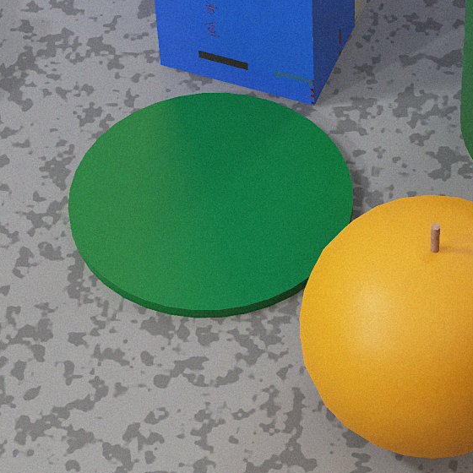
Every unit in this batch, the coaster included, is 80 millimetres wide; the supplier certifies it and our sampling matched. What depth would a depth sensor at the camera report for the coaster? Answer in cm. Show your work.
True size ≈ 8.0 cm (your figure)
Edges: (68, 205), (352, 205)
Size in pixels = 352 − 68 = 284 px
Focal length ≈ 2230 px
Distance = focal length × true size / size in pixels = 2230 × 8.0 / 284 = 62.8 cm
